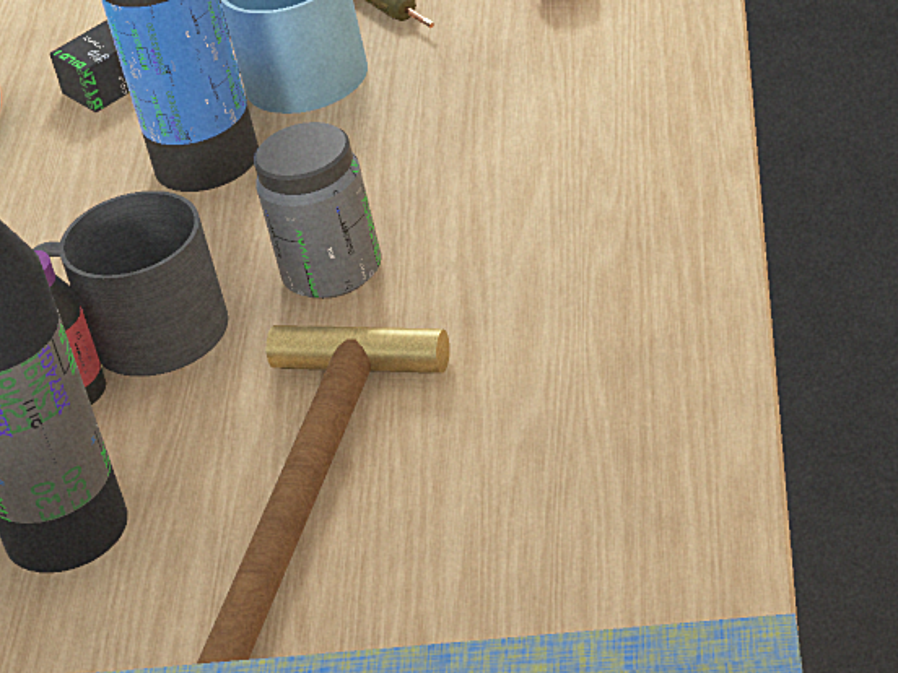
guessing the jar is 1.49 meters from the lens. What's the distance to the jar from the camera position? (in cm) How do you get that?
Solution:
Physical size: about 6.4 cm
Opposite edges: (267, 224), (366, 196)
Size in pixels = sqrt((366 - 267)^2 + (224 - 196)^2) = 103 px
Focal length: about 2480 px
Distance from the camera = focal length * physical size / size in pixels = 2480 * 6.4 / 103 = 154.1 cm
